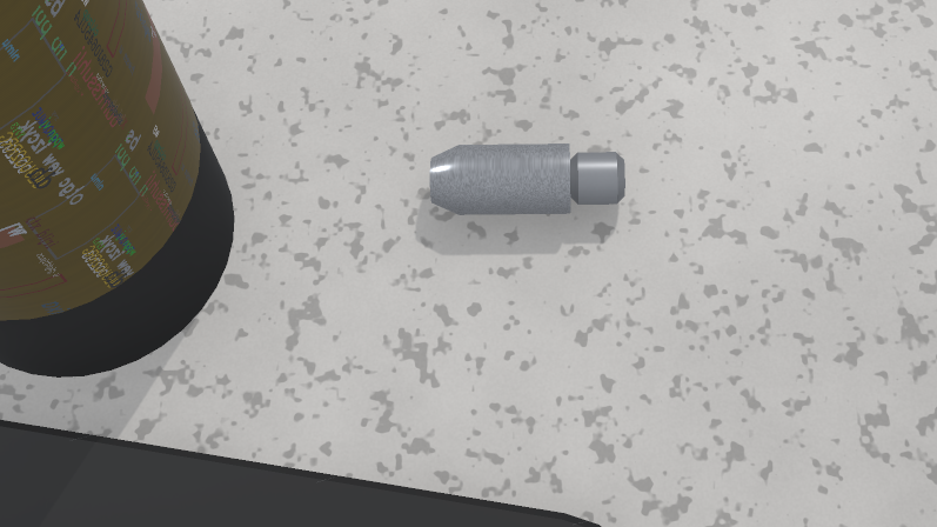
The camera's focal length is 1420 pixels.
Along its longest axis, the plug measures 4.9 centimetres.
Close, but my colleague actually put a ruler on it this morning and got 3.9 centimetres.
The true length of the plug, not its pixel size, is 3.9 centimetres.
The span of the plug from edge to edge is 1.4 centimetres.
